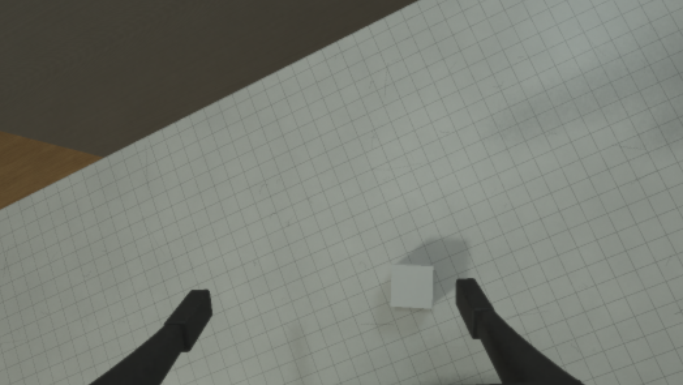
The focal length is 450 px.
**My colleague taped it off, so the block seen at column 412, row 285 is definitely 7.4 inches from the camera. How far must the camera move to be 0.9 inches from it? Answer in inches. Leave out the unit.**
6.5

